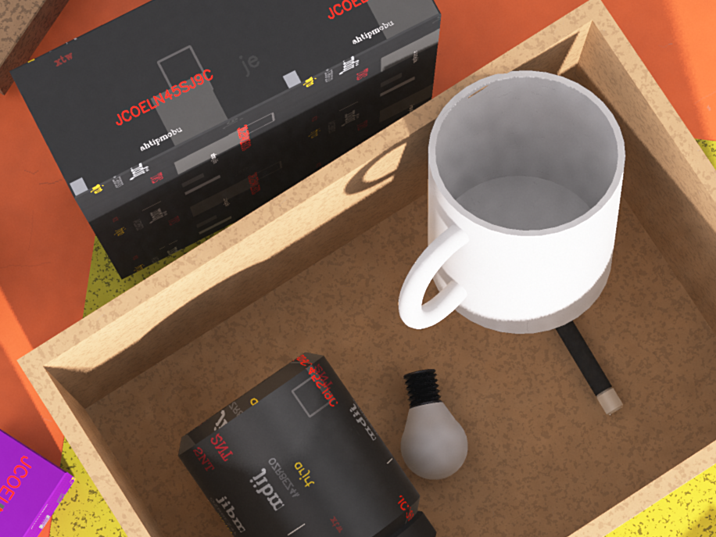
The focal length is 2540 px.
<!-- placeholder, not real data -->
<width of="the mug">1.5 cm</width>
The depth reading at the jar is 112.6 cm.
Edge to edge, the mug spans 8.4 cm.
